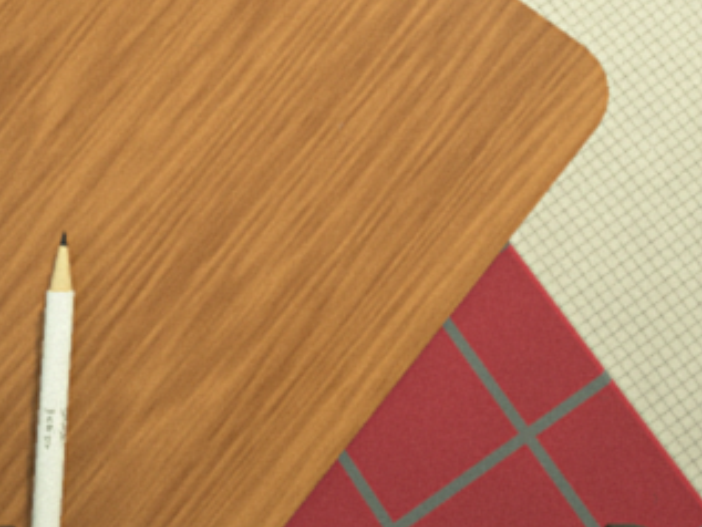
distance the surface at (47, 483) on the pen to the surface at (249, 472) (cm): 5.6
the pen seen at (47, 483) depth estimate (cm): 19.1
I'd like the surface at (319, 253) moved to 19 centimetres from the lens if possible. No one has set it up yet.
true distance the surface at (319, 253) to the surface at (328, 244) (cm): 0.4
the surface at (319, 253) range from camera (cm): 19.7
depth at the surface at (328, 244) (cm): 19.7
